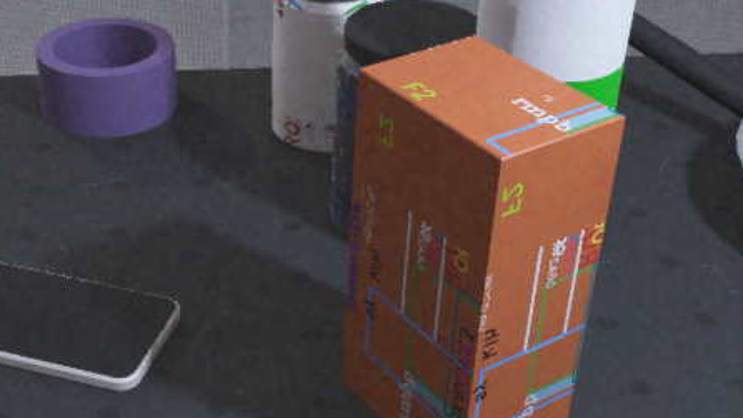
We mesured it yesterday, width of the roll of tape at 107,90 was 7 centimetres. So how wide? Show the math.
Physical size: about 7.0 cm (as stated)
So the width is 7.0 cm.
